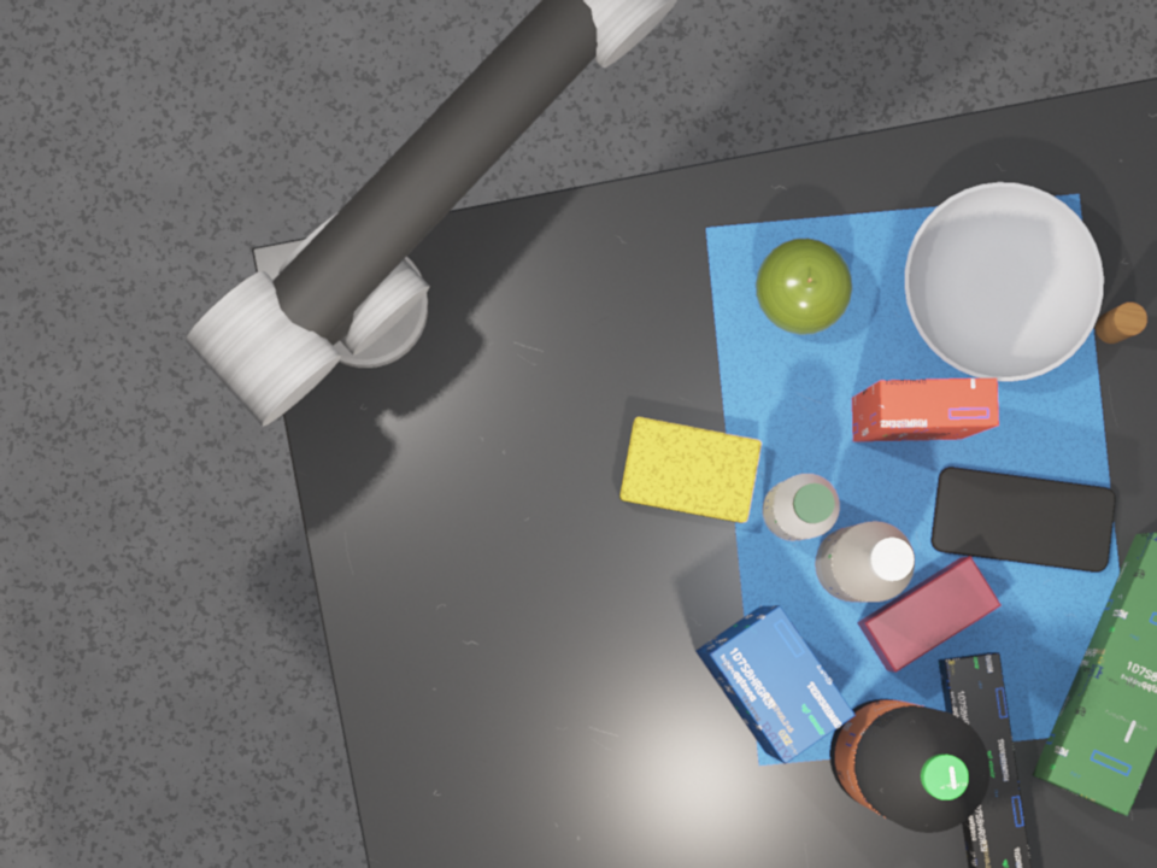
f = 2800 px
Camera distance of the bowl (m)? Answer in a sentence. The distance between the lens and the bowl is 2.25 m.
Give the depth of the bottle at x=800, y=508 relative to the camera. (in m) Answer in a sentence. The z-distance from the camera to the bottle at x=800, y=508 is 2.08 m.
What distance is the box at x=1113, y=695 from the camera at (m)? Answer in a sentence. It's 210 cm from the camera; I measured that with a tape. The depth of the box at x=1113, y=695 is 2.1 m.
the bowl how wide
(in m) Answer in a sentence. The physical width of the bowl comes out to 0.15 m.
